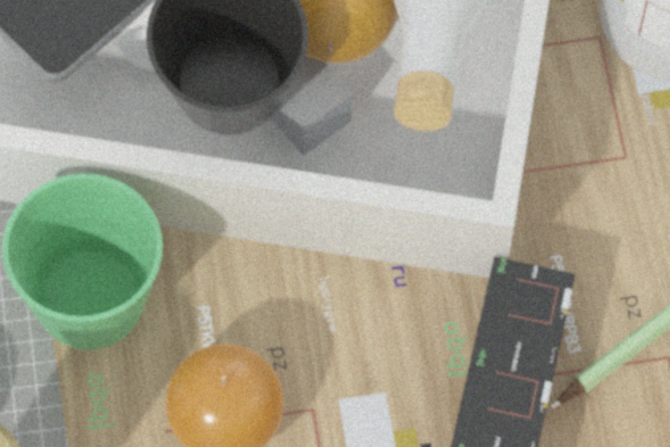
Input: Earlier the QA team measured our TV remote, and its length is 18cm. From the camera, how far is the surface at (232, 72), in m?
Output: 1.75
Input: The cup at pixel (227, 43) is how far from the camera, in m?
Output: 1.75
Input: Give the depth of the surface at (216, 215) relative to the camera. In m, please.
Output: 1.74
